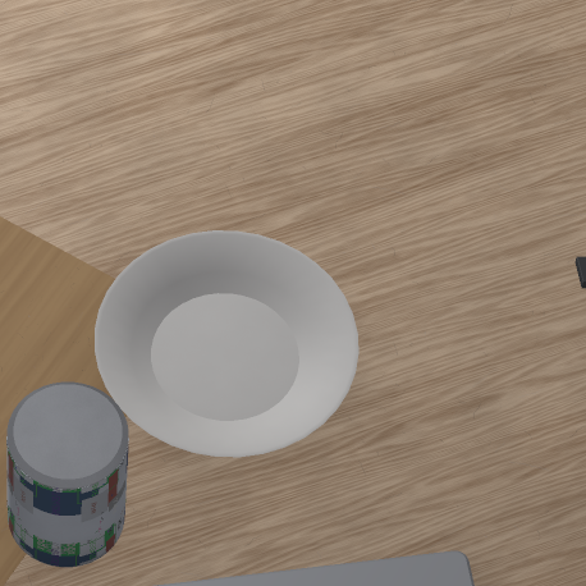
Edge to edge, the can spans 0.07 metres.
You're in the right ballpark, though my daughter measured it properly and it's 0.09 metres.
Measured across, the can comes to 0.09 metres.
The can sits 2.44 metres from the camera.
